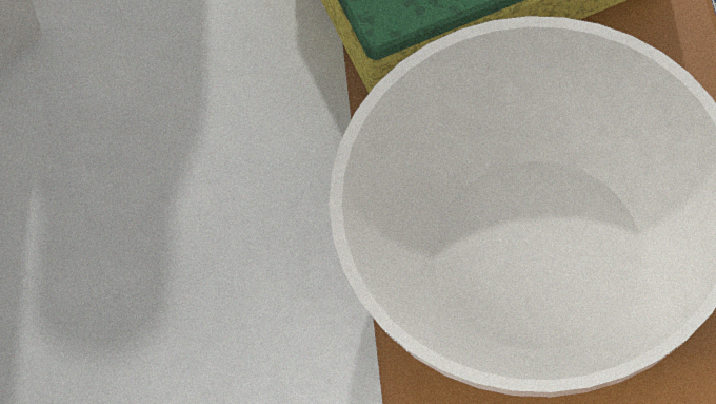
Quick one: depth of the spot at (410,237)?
58.7 cm
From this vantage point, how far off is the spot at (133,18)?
62.9 cm
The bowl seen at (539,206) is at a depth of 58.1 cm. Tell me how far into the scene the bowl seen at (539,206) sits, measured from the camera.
58.1 cm
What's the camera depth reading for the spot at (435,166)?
58.1 cm
